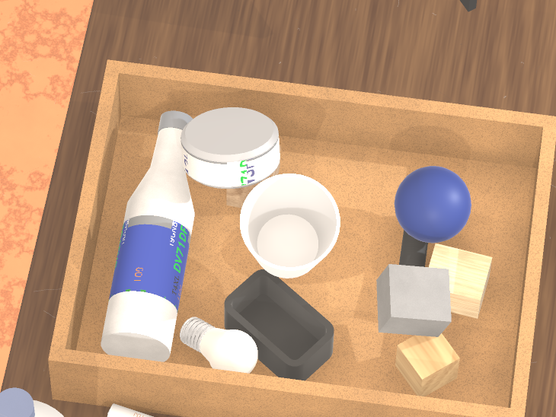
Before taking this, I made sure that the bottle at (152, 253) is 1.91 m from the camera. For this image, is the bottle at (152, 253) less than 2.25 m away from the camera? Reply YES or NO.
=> YES
